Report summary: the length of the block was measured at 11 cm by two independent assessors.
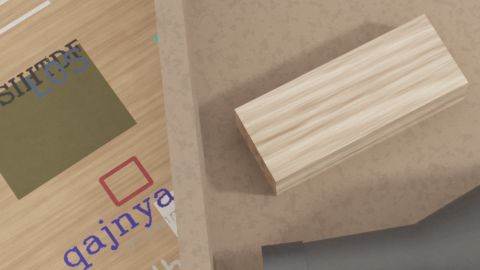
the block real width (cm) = 4.7
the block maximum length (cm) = 11
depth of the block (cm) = 73.3
